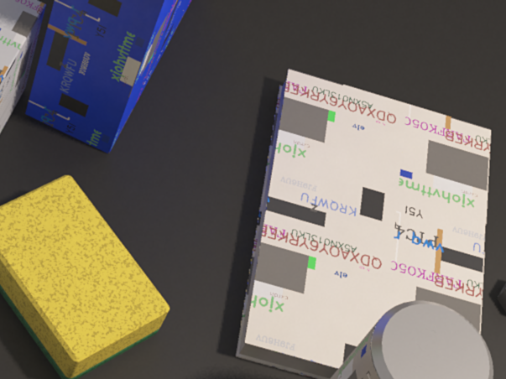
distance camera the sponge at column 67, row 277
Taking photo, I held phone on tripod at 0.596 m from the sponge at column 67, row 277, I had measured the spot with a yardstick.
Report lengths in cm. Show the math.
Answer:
Distance = 59.6 cm, as given
So the depth is 59.6 cm.
